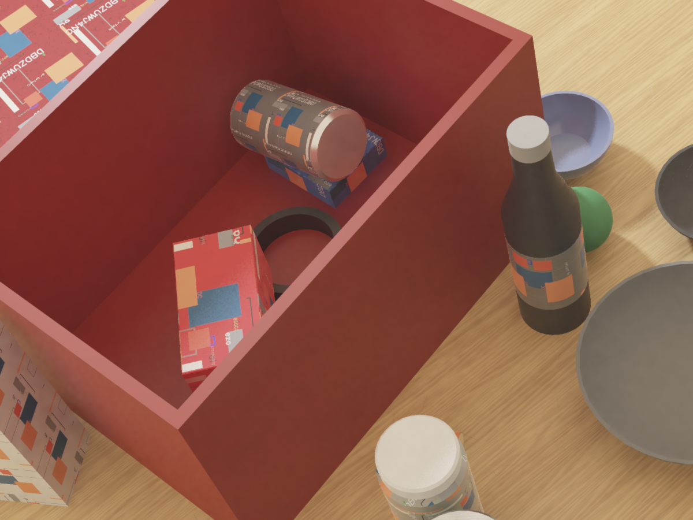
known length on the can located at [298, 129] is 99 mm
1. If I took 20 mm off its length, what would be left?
Going by the figure you gave, it's 79 mm.
